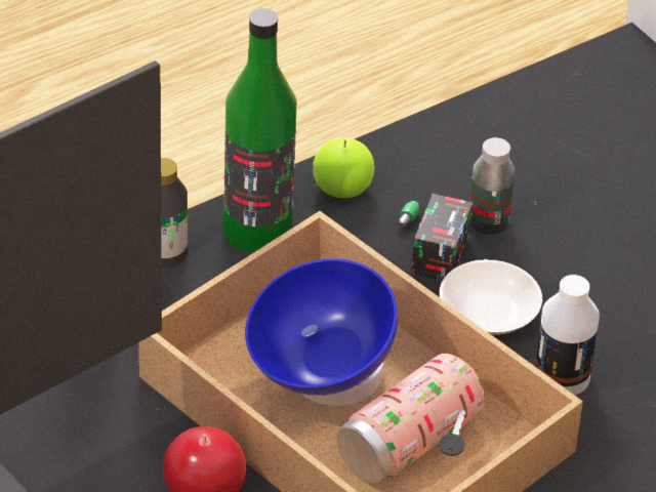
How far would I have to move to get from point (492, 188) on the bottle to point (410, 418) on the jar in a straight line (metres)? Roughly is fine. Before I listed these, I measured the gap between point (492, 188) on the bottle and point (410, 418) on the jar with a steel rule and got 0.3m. 0.3m
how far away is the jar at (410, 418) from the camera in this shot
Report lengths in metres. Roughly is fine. around 2.3m
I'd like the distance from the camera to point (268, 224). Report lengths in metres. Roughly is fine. around 2.5m
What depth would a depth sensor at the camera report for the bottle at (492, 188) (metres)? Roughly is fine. around 2.5m
